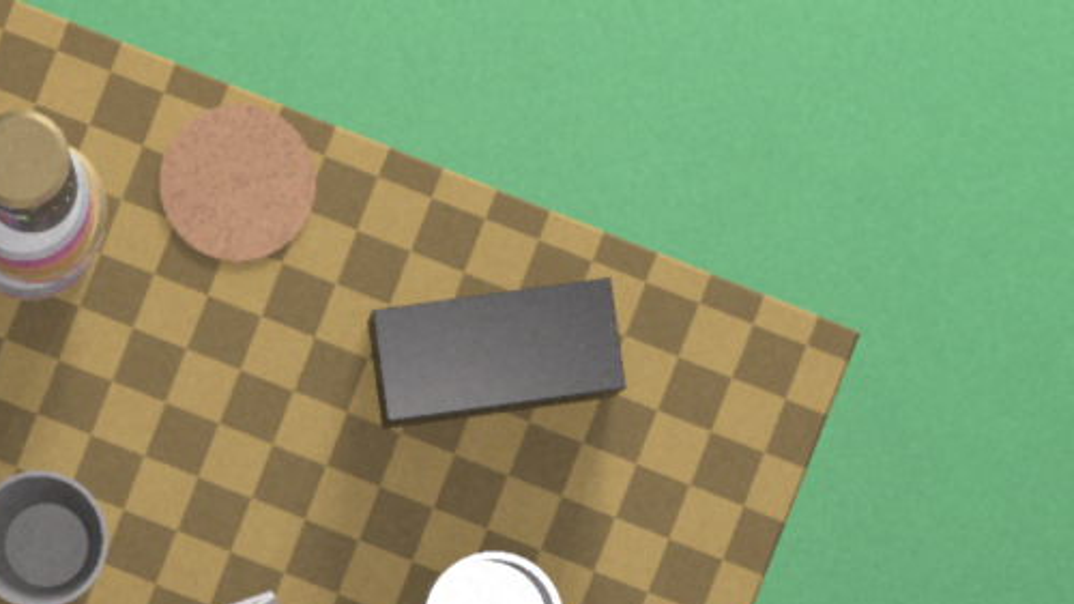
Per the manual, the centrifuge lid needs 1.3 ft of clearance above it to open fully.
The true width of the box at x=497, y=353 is 0.2 ft.
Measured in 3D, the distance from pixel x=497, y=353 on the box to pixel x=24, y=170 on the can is 1.2 ft.
